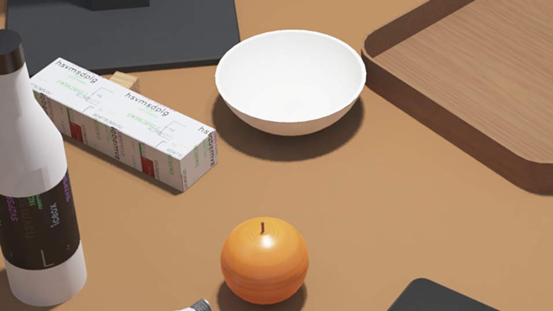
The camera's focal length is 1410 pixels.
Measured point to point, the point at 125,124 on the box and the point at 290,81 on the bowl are 0.6 feet apart.
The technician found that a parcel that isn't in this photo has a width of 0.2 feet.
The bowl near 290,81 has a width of 0.4 feet.
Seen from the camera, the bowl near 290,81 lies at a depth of 4.3 feet.
